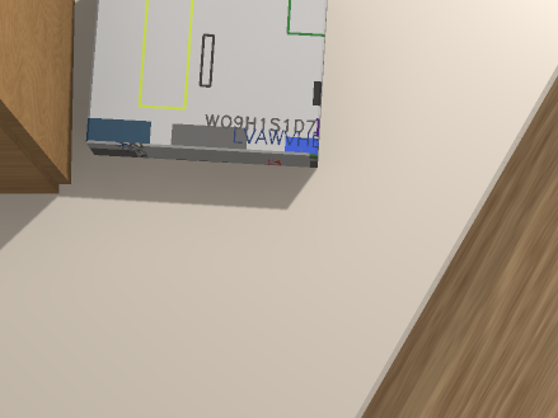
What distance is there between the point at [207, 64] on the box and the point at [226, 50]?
0.9 cm.

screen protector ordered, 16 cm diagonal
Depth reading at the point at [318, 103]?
68.5 cm.

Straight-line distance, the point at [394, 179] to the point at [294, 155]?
4.5 cm.

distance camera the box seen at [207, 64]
68.8 cm.

